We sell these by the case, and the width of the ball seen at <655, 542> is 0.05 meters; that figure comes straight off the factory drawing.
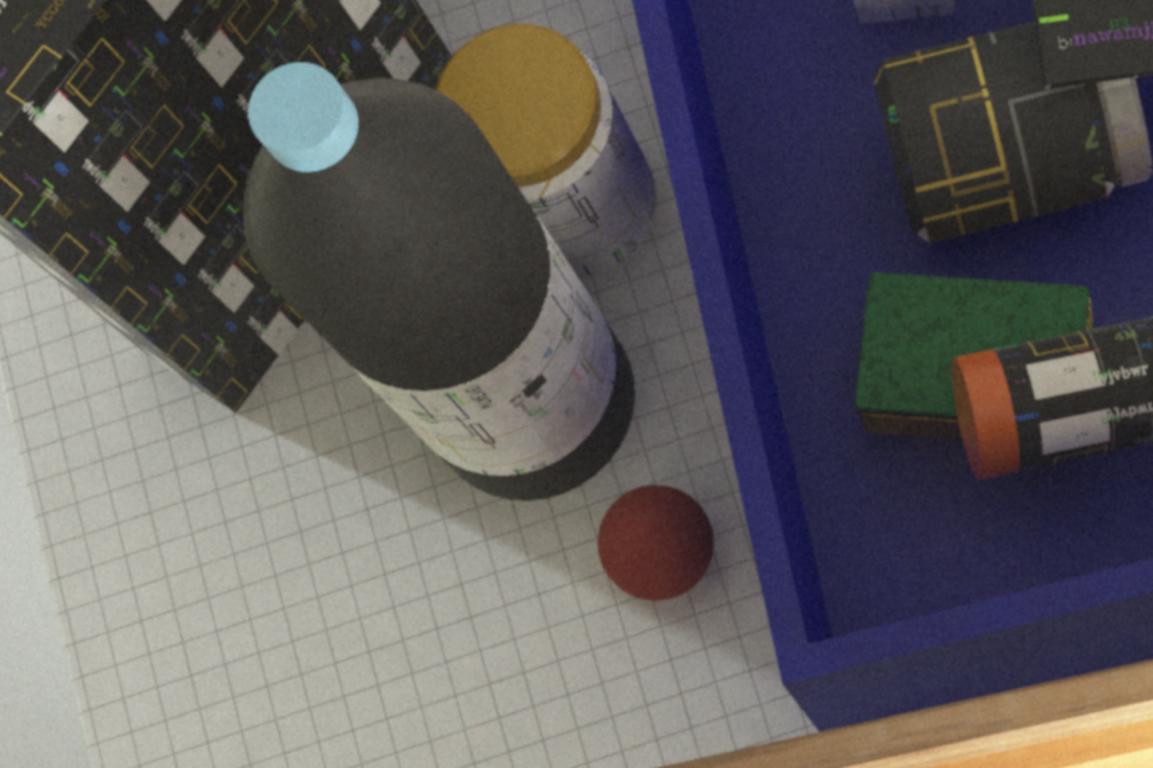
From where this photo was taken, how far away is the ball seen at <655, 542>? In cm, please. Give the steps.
Physical size: about 5.0 cm, as given
Opposite edges: (614, 501), (696, 583)
Apparent size = sqrt((696 - 614)^2 + (583 - 501)^2) = 116 px
Focal length: about 2740 px
Distance = focal length * physical size / apparent size = 2740 * 5.0 / 116 = 118.1 cm
